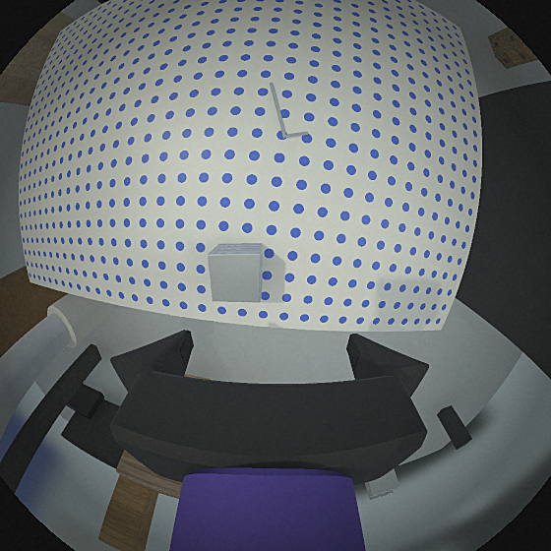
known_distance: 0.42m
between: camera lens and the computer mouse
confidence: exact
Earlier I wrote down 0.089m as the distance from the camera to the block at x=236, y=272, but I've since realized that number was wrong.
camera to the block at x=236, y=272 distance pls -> About 0.175m
